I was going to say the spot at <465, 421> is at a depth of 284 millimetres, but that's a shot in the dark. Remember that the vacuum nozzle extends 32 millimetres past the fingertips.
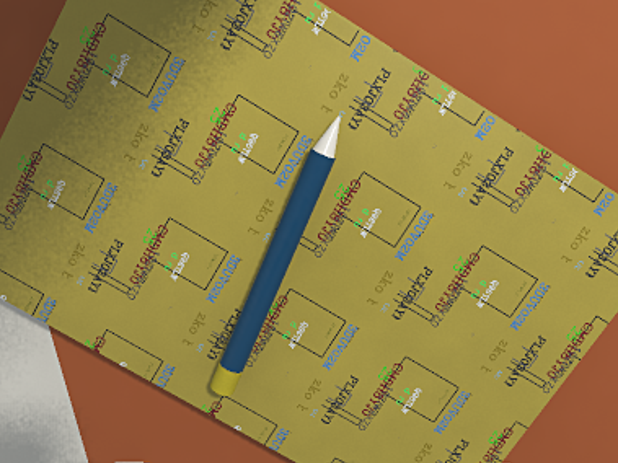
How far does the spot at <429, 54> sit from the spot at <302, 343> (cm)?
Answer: About 11.6 cm.
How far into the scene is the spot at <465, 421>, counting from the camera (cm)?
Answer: About 23.7 cm.
